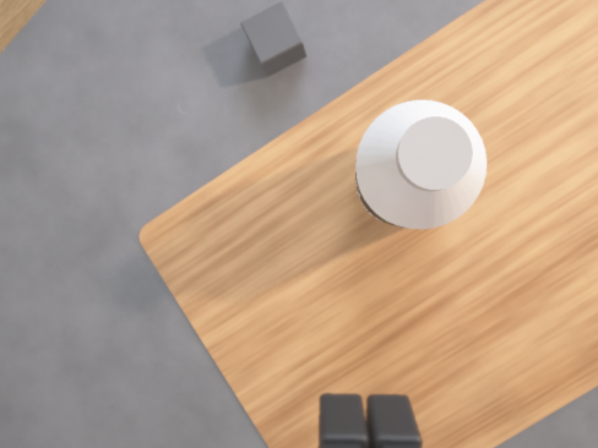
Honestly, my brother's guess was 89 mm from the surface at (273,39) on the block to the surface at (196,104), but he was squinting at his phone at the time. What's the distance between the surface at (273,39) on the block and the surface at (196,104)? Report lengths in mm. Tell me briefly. Roughly 78 mm in a straight line.
